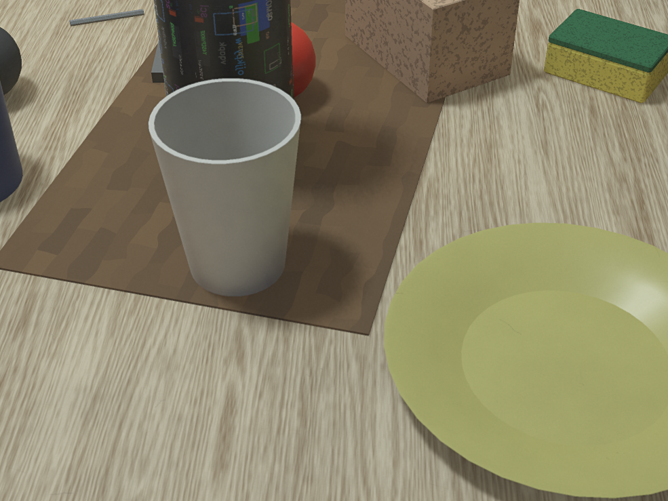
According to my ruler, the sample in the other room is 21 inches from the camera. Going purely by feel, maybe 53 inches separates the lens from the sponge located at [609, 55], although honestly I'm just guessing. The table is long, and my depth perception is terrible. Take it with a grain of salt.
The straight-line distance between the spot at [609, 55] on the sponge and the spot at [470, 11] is 4.5 inches.
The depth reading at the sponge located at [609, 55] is 31 inches.
